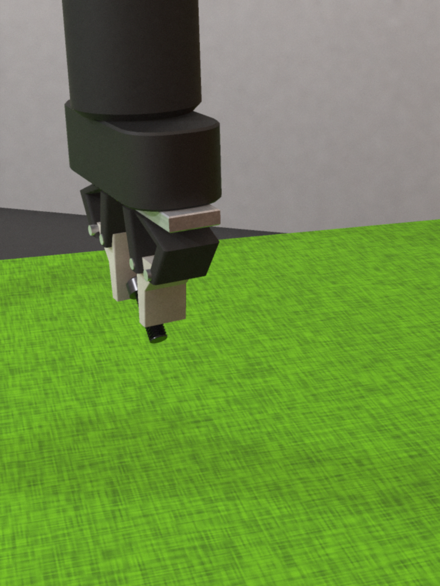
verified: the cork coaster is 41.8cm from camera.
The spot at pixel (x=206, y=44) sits 368.4cm from the camera.
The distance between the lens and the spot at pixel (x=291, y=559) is 49.6cm.
